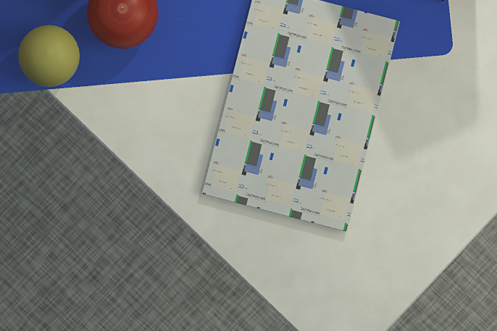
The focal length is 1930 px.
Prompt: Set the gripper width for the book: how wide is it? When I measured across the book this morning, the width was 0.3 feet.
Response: 0.3 feet

